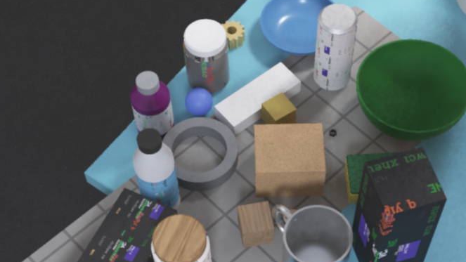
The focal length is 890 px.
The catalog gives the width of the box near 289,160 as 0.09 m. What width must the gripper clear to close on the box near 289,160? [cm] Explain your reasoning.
Actual size = 9.0 cm (your figure)
There's nothing to calculate: the width is 9.0 cm.
